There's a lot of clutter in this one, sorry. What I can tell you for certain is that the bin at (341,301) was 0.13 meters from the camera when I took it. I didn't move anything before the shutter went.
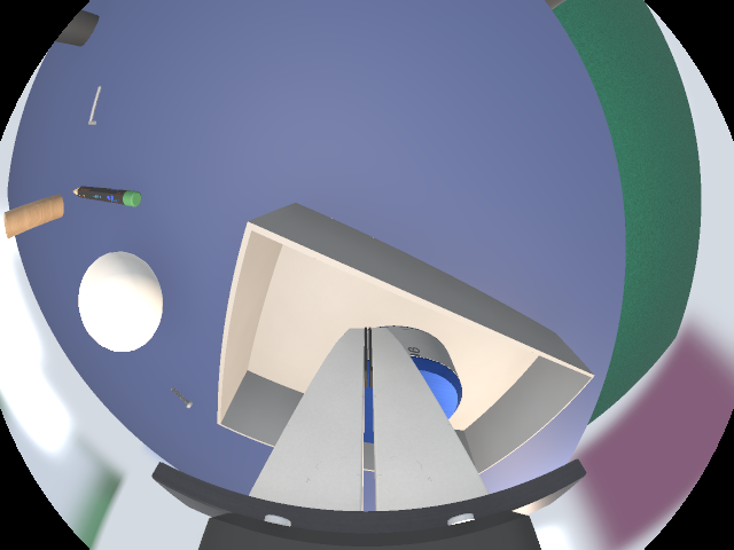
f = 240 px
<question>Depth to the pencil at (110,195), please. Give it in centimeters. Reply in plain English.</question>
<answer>The camera is 9.3 centimeters from the pencil at (110,195).</answer>
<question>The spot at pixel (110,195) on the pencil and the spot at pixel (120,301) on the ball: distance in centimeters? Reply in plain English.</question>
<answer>It comes to 8.4 centimeters.</answer>
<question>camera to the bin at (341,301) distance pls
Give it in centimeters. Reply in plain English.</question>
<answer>The depth is 13 centimeters.</answer>
